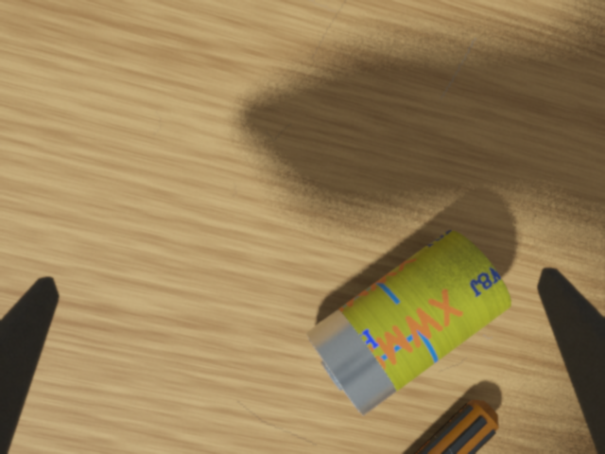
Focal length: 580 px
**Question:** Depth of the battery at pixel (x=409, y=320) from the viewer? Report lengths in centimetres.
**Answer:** 18.1 cm

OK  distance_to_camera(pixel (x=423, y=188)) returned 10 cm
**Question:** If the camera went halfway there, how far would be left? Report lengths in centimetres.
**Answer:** 5 cm

